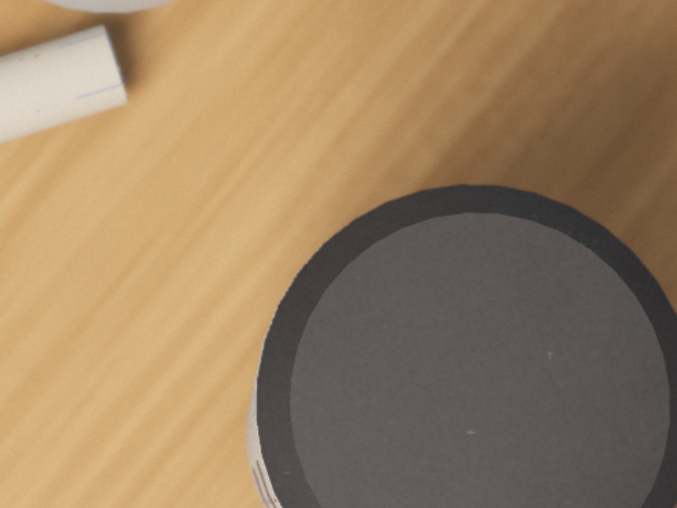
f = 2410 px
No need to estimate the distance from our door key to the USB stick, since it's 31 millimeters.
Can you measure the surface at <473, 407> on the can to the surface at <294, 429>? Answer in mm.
The distance is about 21 millimeters.
